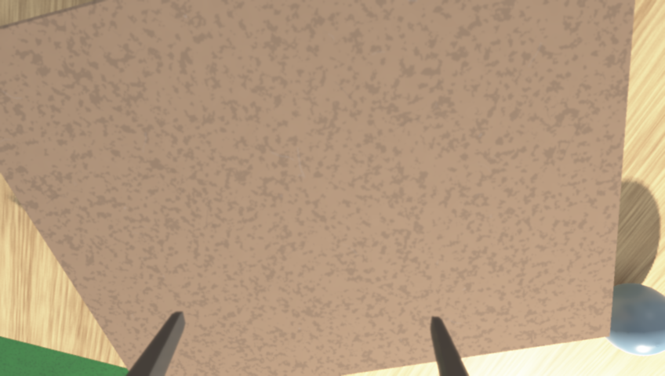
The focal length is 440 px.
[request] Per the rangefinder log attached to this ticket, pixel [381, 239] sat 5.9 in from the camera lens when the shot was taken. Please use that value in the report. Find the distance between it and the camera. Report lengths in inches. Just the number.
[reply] 5.9
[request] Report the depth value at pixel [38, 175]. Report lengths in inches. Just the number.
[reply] 5.5
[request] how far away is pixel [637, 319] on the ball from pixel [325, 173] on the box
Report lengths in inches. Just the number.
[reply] 8.2
